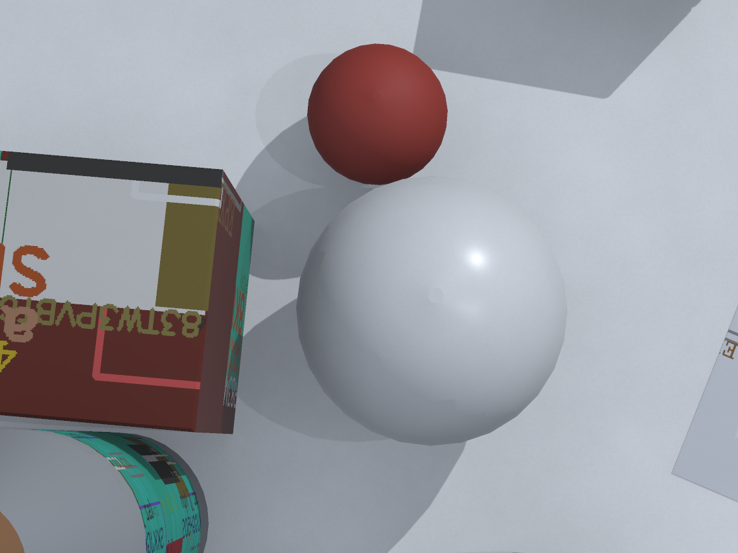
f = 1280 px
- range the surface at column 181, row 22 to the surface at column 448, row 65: 82 mm.
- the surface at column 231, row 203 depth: 327 mm.
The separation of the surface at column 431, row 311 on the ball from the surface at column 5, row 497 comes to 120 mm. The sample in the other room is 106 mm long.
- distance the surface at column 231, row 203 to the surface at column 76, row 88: 95 mm.
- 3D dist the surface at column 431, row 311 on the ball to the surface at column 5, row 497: 120 mm.
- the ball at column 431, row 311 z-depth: 327 mm.
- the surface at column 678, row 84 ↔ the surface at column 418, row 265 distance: 134 mm.
